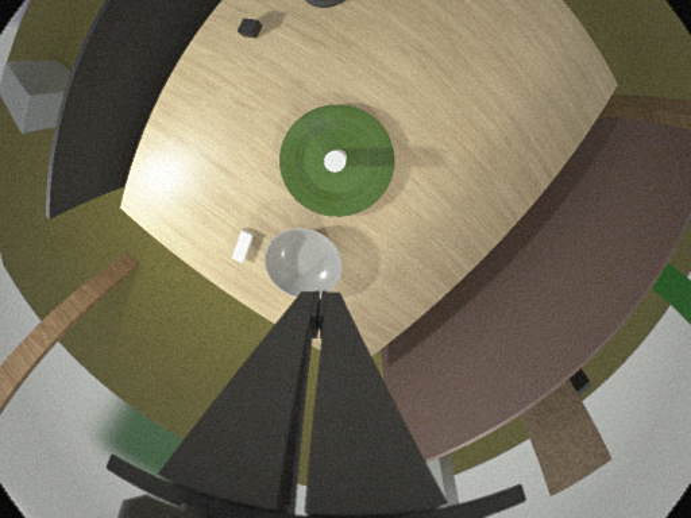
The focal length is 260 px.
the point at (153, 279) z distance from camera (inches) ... 53
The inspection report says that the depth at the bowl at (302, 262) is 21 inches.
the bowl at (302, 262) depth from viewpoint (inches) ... 21
